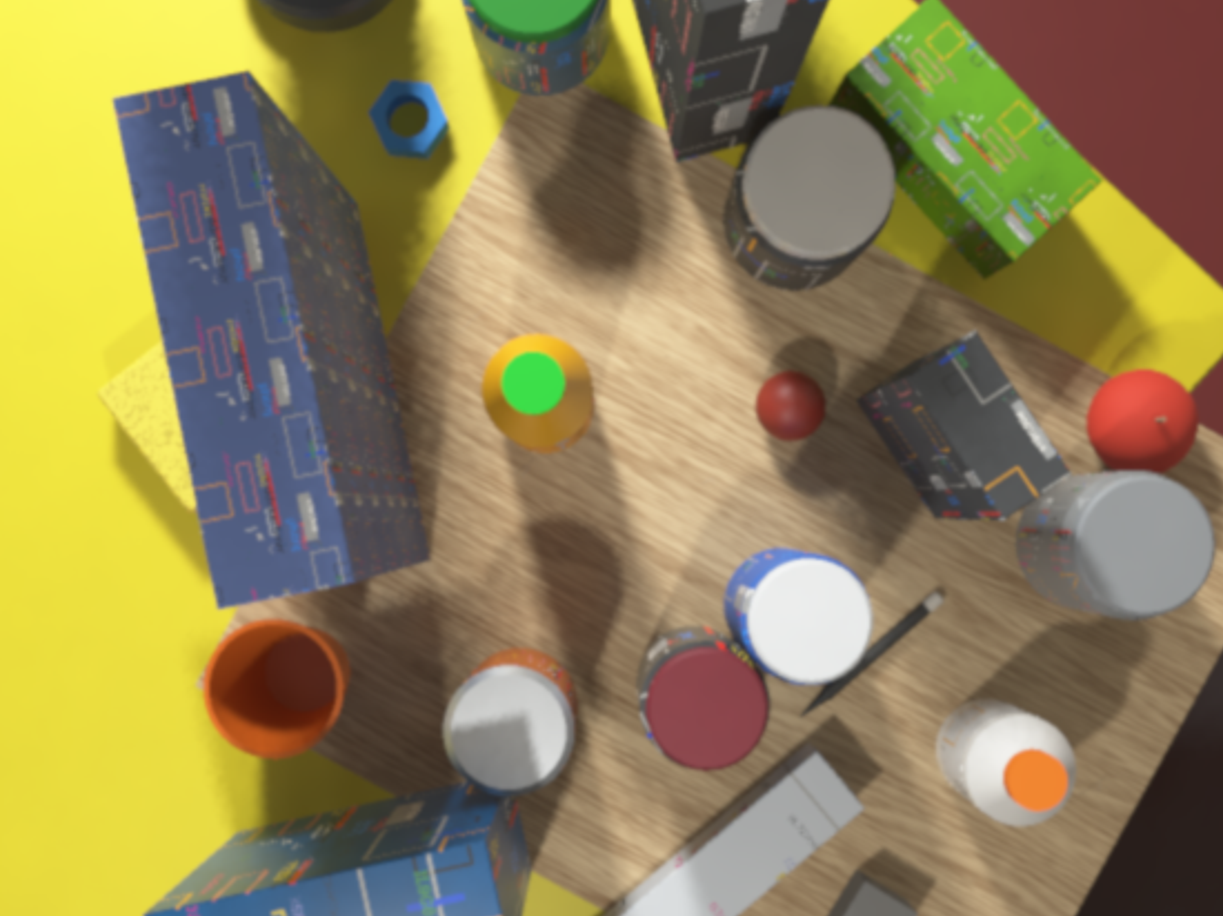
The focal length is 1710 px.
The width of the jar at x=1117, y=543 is 7.3cm.
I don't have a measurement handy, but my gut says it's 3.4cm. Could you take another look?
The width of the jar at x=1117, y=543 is 7.3cm.
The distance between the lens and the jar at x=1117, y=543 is 86.2cm.
